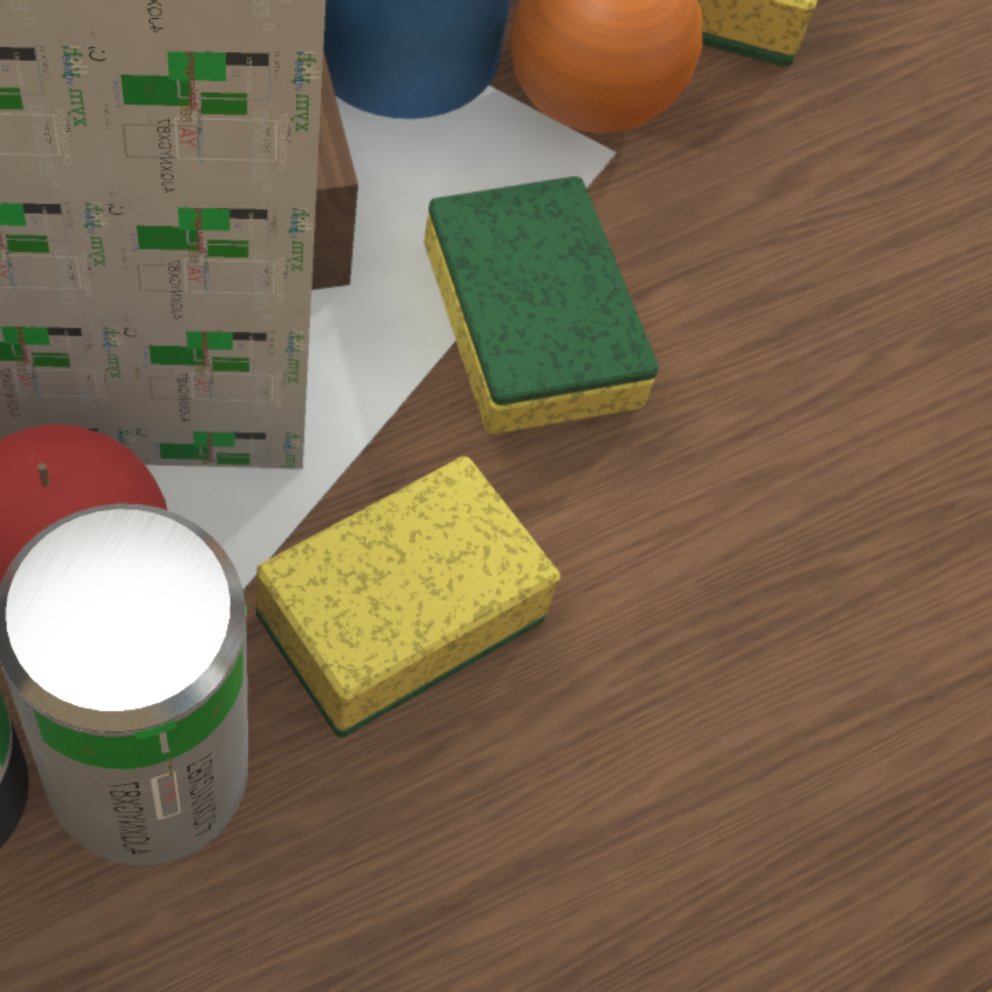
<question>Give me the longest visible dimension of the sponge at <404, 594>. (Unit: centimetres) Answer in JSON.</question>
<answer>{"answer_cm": 9}</answer>
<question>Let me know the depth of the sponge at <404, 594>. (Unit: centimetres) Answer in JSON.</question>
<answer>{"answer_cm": 49.9}</answer>
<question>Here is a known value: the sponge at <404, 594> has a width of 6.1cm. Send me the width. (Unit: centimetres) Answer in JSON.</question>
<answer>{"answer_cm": 6.1}</answer>
